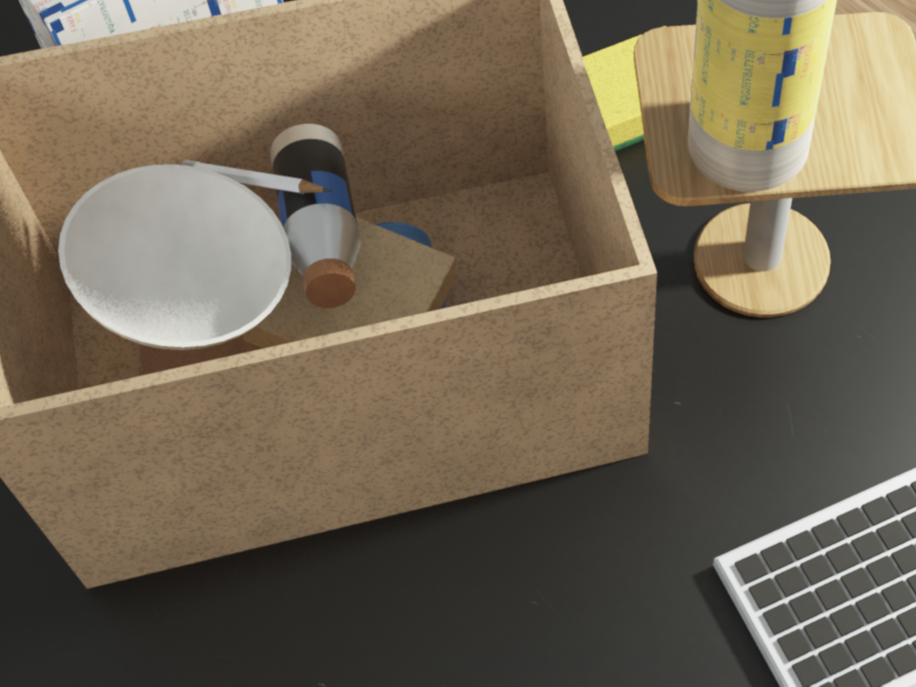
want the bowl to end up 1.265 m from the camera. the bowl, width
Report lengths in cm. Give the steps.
Distance: about 88.8 cm
Edges: (60, 234), (288, 279)
Apparent span = sqrt((288 - 60)^2 + (279 - 234)^2) = 232 px
Focal length: about 1490 px
Real span = distance * apparent span / focal length = 88.8 * 232 / 1490 = 13.8 cm
